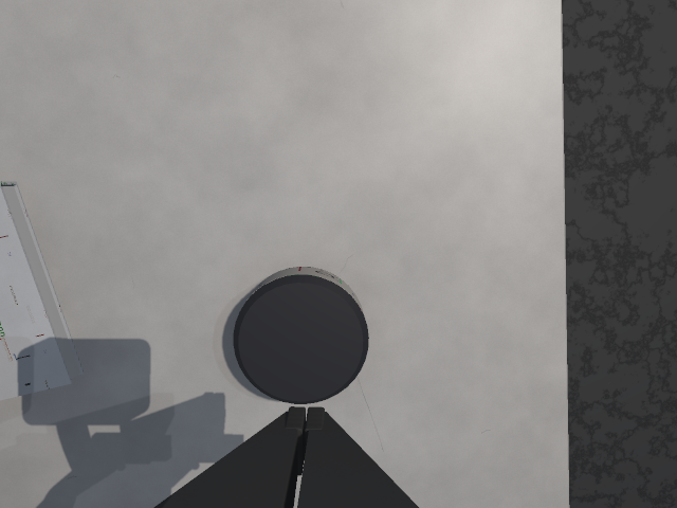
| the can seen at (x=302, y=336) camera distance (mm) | 267 |
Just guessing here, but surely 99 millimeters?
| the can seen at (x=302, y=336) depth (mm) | 267 |
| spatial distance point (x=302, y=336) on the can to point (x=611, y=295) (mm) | 1232 |
